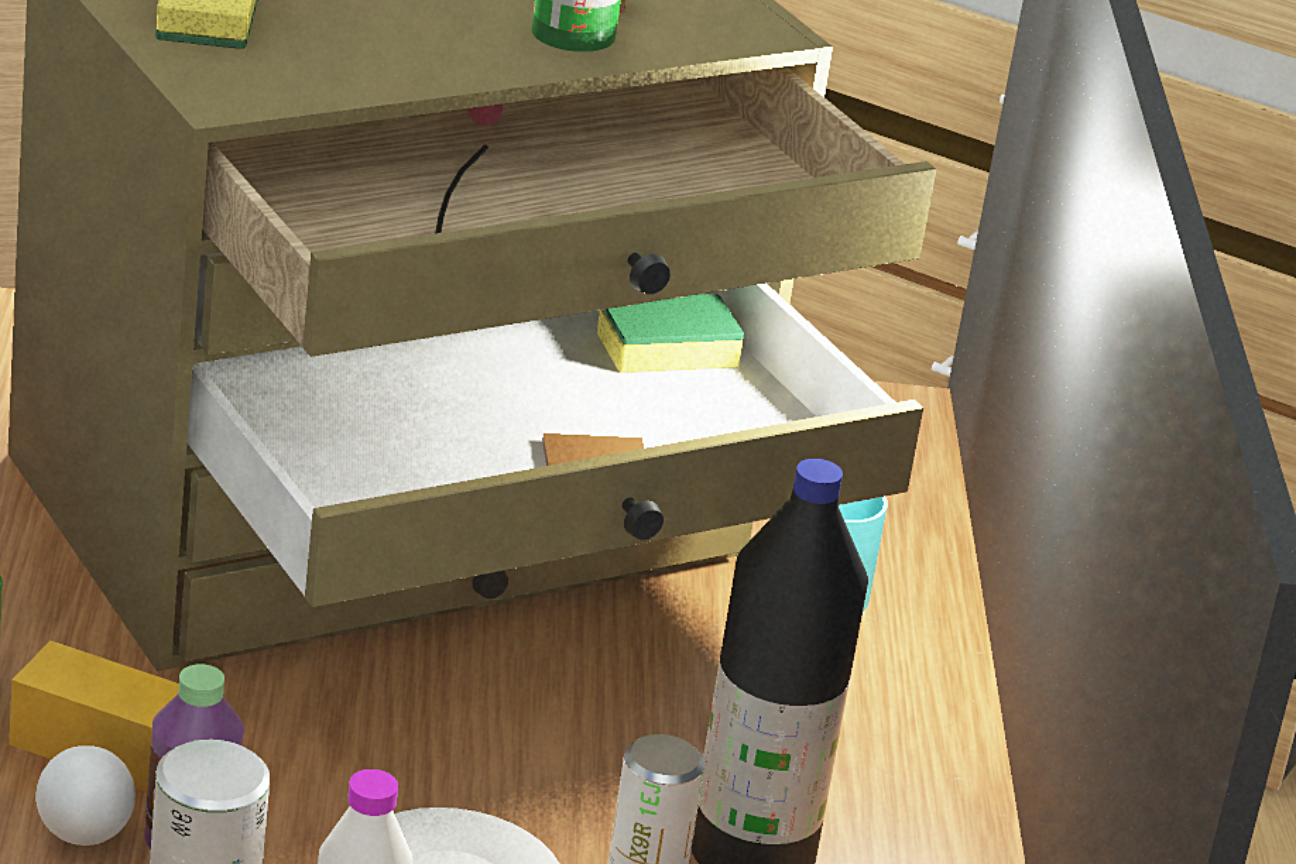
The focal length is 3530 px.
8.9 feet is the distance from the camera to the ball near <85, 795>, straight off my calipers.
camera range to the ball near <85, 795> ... 8.9 feet
